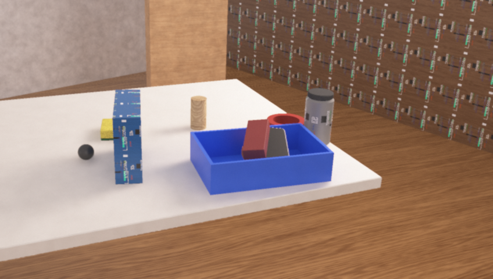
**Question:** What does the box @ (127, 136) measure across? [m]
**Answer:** 0.06 m

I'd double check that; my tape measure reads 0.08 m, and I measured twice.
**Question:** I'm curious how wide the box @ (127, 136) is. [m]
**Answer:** 0.08 m

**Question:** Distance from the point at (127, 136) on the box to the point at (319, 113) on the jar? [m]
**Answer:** 0.69 m

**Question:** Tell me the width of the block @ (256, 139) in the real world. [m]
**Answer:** 0.08 m

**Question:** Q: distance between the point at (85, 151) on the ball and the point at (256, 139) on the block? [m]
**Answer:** 0.55 m

